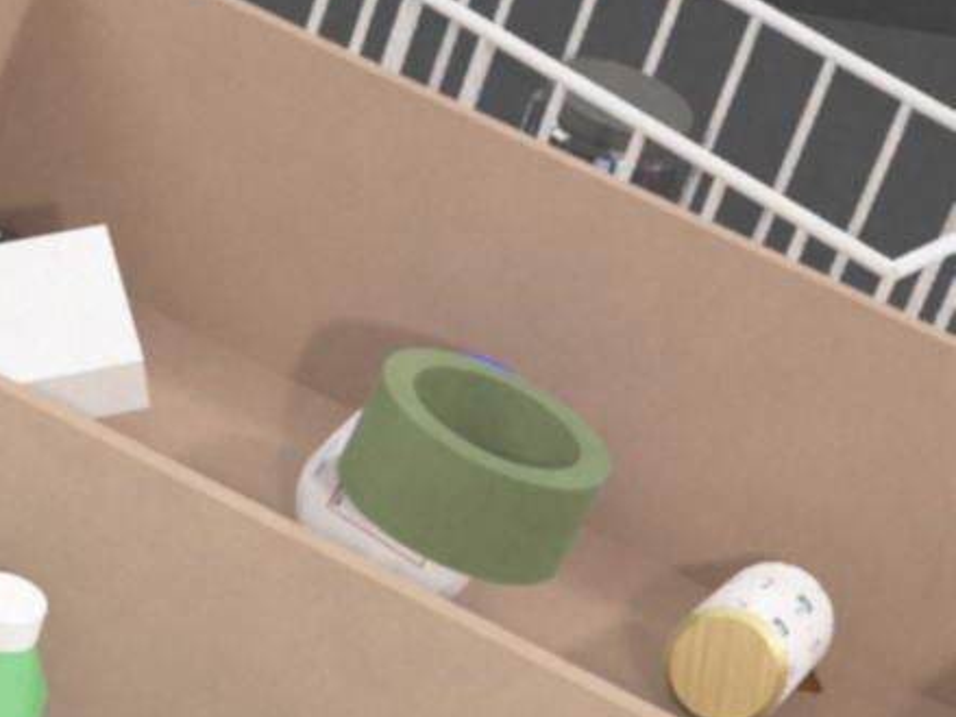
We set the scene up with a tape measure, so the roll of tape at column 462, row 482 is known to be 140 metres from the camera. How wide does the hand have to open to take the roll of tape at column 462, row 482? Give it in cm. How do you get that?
140 metres can't be right, so I'll go by the picture.
Depth: about 141.6 cm
Opposite edges: (363, 412), (583, 522)
Span in pixels = sqrt((583 - 363)^2 + (522 - 412)^2) = 246 px
Focal length: about 3470 px
Real span = depth * span in pixels / focal length = 141.6 * 246 / 3470 = 10.0 cm
